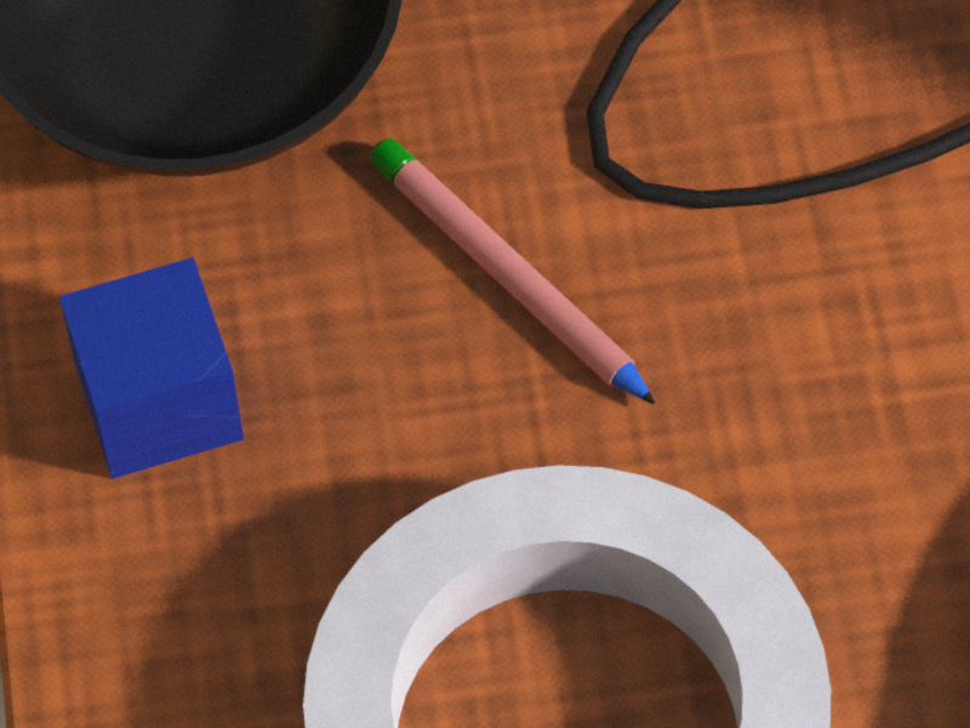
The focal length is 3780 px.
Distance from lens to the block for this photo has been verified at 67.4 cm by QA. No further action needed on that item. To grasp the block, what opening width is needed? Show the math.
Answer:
Distance = 67.4 cm (your figure)
Endpoints: (83, 388), (223, 346)
Size in the image = sqrt((223 - 83)**2 + (388 - 346)**2) = 146 px
Physical size = distance * size in the image / focal length = 67.4 * 146 / 3780 = 2.6 cm
